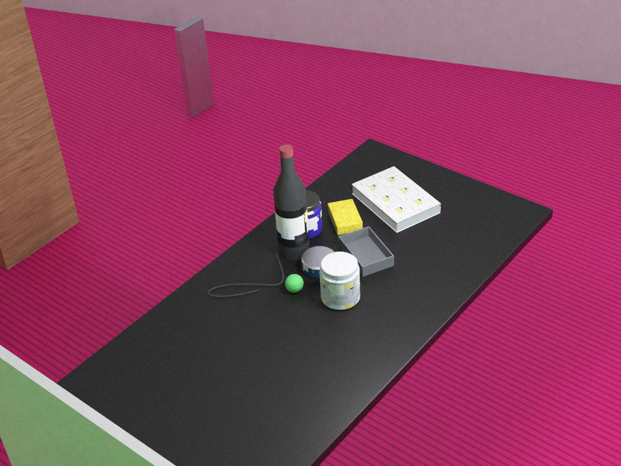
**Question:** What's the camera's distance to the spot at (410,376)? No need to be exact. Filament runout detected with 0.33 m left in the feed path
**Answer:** It's 3.3 m away.

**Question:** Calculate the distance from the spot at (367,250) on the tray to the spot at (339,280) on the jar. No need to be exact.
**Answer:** About 0.2 m, straight-line.

